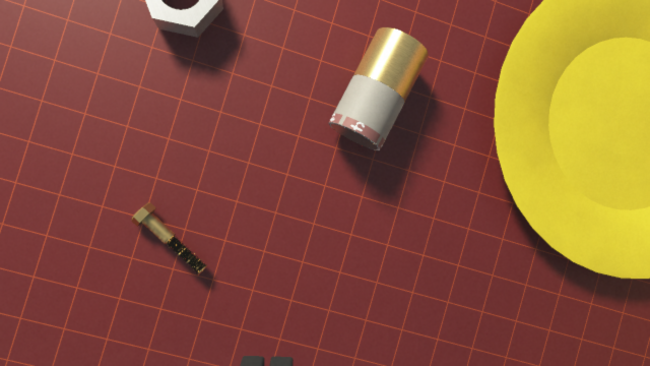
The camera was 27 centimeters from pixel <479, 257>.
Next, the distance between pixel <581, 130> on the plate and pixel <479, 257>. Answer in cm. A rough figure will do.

about 9 centimeters

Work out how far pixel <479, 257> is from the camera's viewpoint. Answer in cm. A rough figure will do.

27 centimeters

